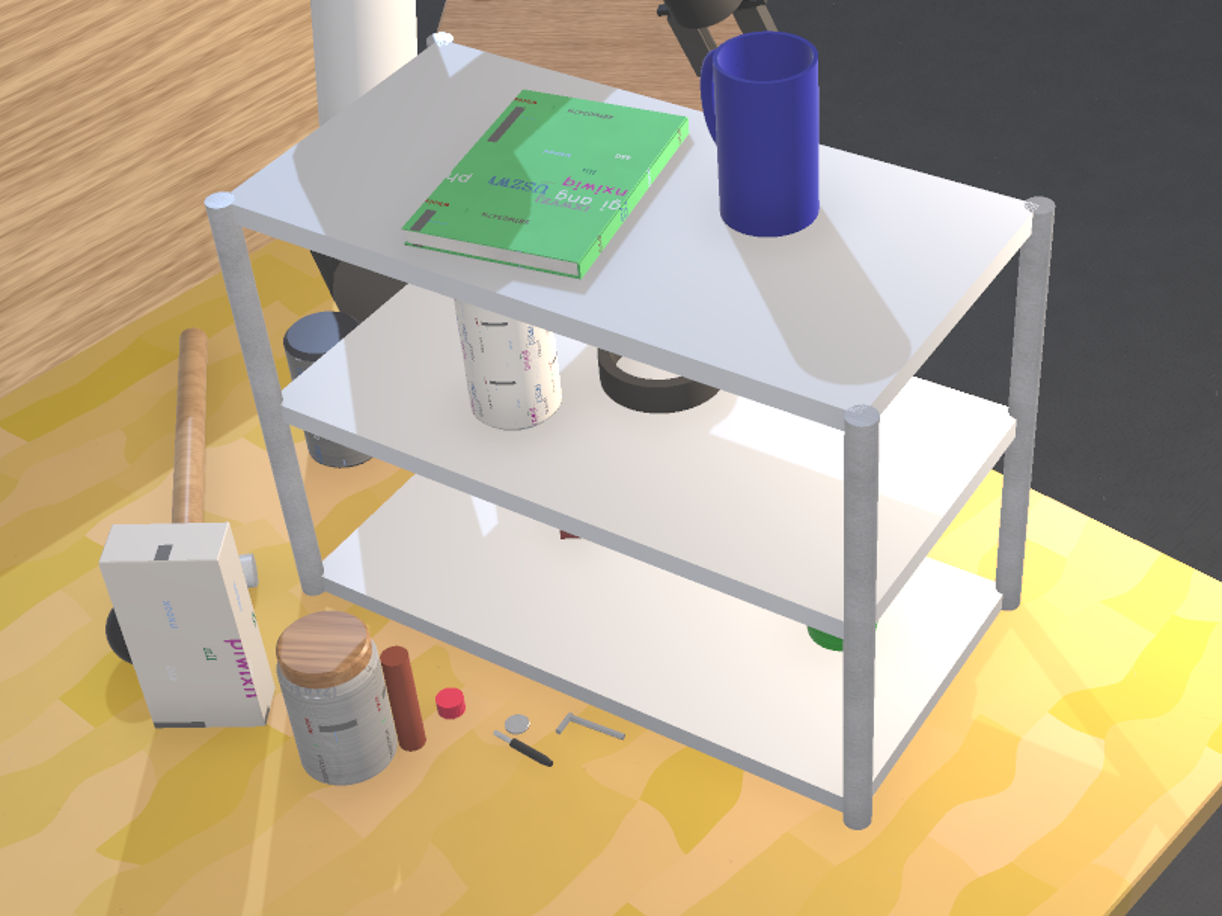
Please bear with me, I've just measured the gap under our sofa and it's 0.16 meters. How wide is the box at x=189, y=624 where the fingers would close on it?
About 0.09 meters

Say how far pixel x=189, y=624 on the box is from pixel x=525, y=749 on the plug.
About 0.25 meters

